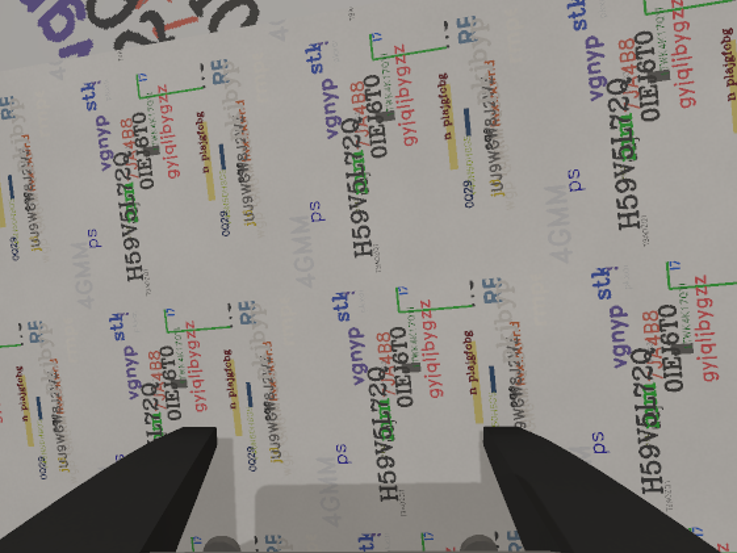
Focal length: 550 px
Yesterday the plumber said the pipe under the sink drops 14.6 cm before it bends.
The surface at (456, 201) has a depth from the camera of 13.7 cm.
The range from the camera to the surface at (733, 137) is 12.8 cm.
